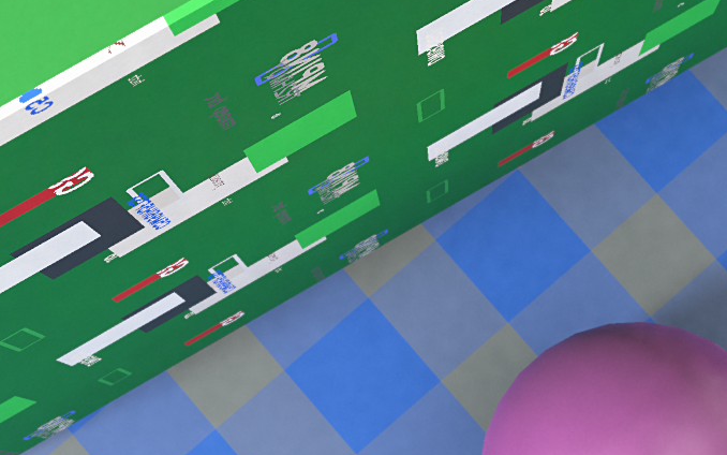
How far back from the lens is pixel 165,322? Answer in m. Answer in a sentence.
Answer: Pixel 165,322 is at a depth of 0.302 metres.
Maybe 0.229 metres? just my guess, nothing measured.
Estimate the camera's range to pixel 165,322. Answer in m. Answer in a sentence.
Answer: The distance from the camera to pixel 165,322 is 0.302 metres.
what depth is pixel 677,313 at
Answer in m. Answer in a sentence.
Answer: The z-distance from the camera to pixel 677,313 is 0.344 metres.
